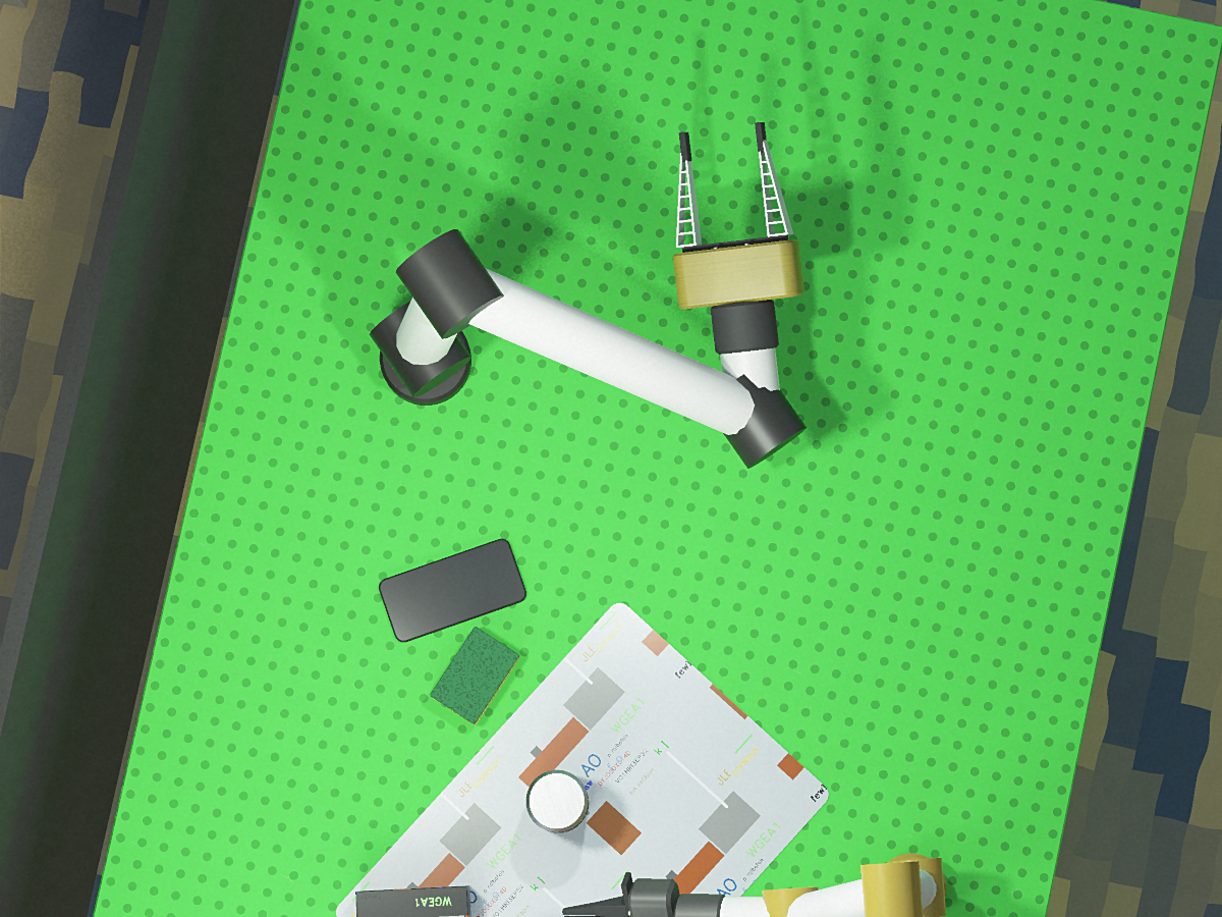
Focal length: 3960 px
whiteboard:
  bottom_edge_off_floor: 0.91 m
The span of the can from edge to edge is 0.07 m.
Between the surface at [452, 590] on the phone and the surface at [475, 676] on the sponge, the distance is 0.1 m.
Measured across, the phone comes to 0.07 m.
